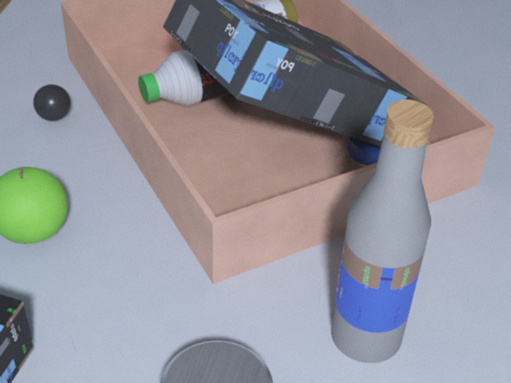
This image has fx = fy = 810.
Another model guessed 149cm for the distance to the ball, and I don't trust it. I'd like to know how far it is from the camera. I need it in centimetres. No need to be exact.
86
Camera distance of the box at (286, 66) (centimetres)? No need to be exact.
69
